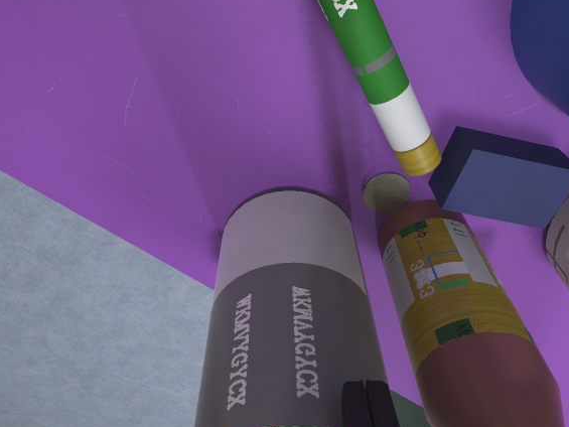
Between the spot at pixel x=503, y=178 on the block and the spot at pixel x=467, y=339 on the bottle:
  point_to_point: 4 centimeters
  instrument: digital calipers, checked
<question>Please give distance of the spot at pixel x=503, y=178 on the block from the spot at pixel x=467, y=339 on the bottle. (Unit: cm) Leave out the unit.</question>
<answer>4</answer>
